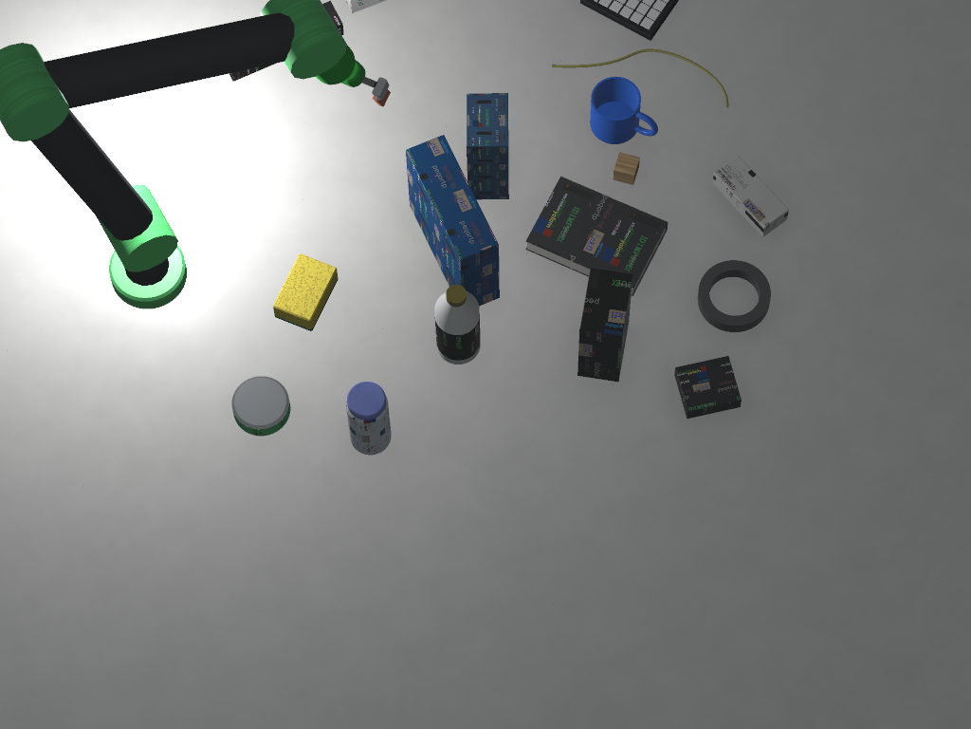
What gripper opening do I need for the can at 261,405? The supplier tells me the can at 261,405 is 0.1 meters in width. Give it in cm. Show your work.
Actual size = 10.0 cm (your figure)
There's nothing to calculate: the width is 10.0 cm.
